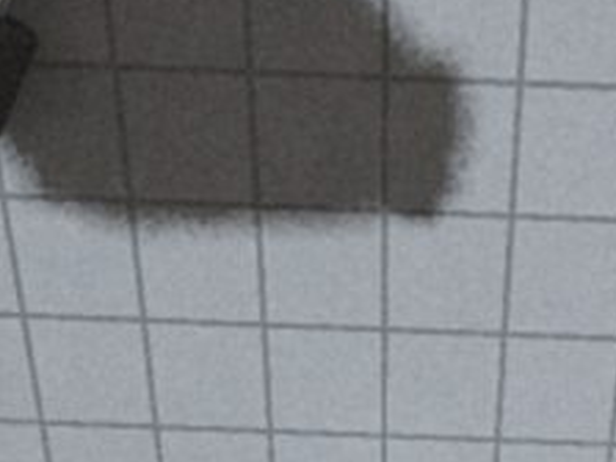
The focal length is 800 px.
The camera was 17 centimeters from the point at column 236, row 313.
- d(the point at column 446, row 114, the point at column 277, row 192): 4 centimeters
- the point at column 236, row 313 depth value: 17 centimeters
